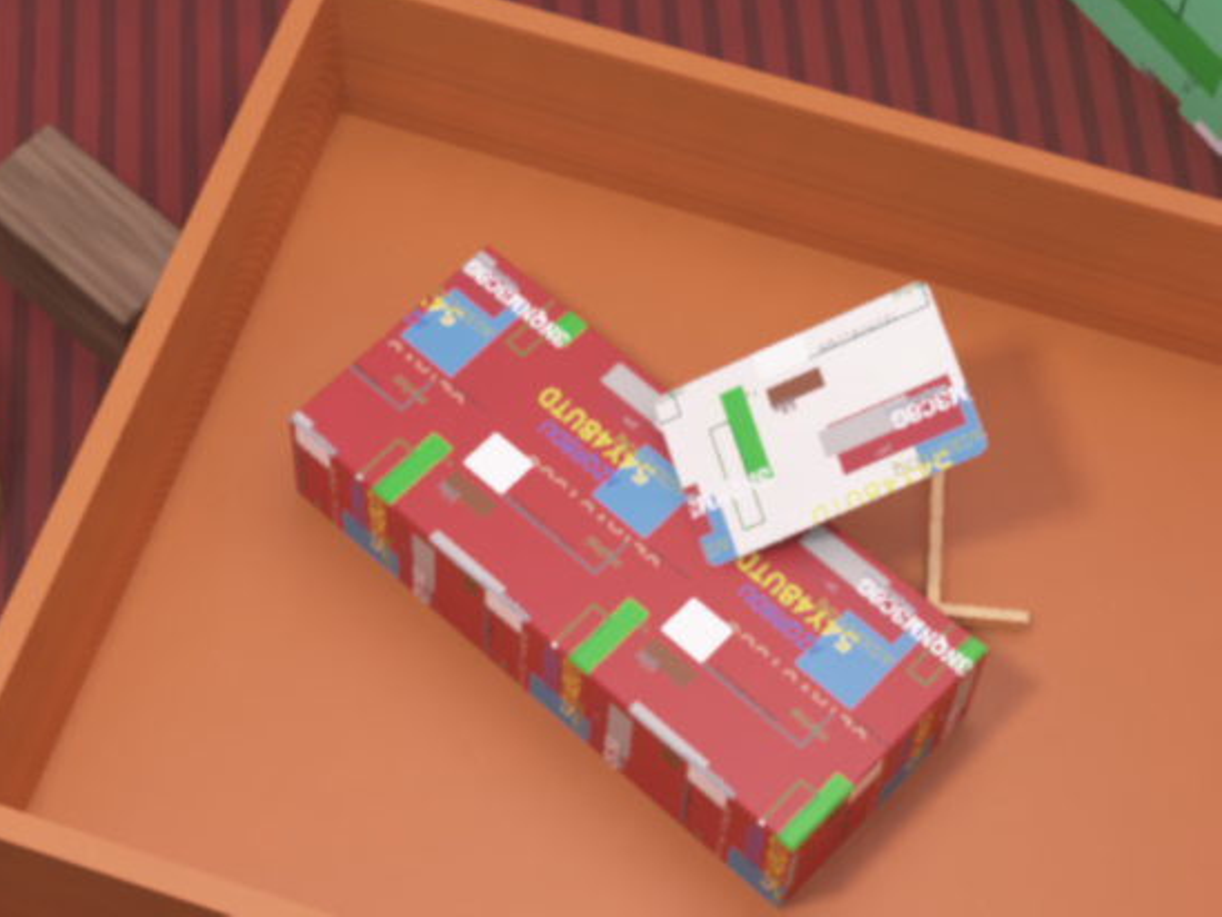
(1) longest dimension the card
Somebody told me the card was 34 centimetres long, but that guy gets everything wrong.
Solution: 8.5 centimetres
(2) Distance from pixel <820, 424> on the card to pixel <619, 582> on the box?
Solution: 7.2 centimetres
